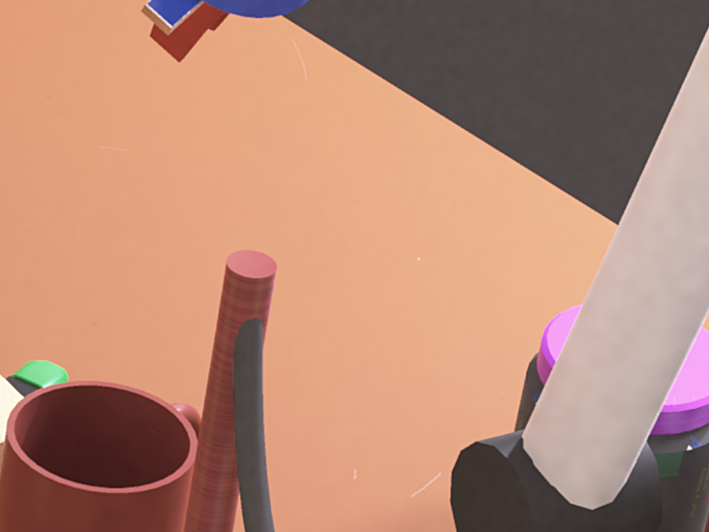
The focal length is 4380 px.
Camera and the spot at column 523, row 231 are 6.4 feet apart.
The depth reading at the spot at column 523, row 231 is 6.4 feet.
